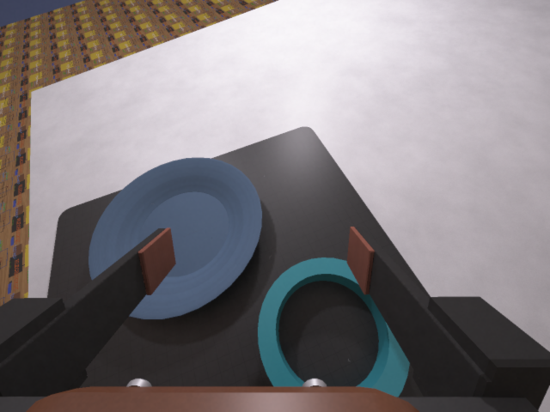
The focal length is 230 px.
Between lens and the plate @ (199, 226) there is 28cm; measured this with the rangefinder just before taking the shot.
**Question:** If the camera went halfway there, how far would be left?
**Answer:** 14cm.

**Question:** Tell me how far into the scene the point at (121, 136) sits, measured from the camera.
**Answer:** 39.2cm.

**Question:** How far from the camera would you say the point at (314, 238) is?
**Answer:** 26.3cm.

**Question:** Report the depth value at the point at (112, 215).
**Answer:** 28.1cm.

